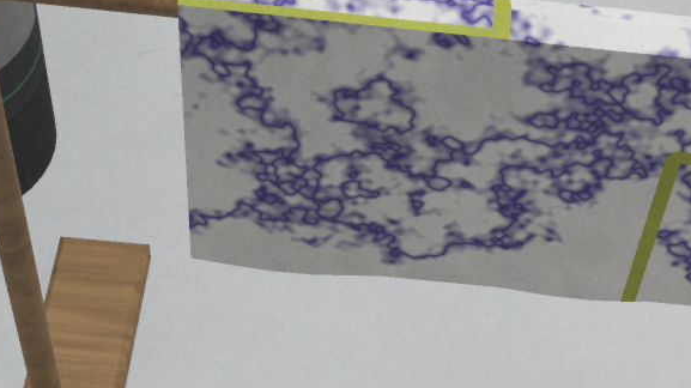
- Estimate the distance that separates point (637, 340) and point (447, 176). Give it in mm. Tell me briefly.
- 200 millimeters
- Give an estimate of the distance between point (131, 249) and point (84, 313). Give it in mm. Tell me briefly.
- Around 29 millimeters, point to point.
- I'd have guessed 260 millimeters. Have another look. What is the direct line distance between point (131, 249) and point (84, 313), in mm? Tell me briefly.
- 29 millimeters
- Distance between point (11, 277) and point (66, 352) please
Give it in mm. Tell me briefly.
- ~101 millimeters
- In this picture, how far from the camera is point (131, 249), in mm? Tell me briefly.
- I'd estimate 514 millimeters.
